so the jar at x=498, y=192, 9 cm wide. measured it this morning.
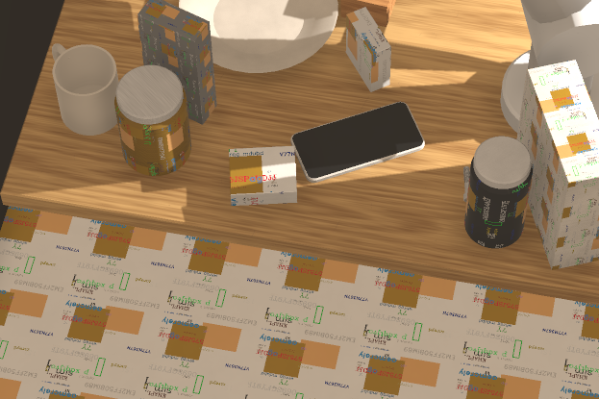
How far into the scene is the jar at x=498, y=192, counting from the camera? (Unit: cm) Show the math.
Physical size: about 9.0 cm (from the question)
Endpoints: (468, 188), (527, 196)
Size in pixels = sqrt((527 - 468)^2 + (196 - 188)^2) = 60 px
Focal length: about 1950 px
Distance from the camera = focal length * physical size / size in pixels = 1950 * 9.0 / 60 = 292.5 cm
